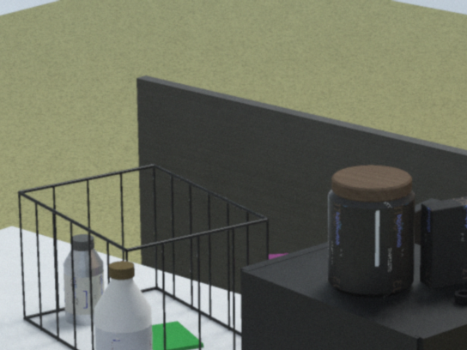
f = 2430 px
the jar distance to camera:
2.47 m
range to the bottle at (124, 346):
2.84 m
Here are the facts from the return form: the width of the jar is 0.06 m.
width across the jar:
0.06 m
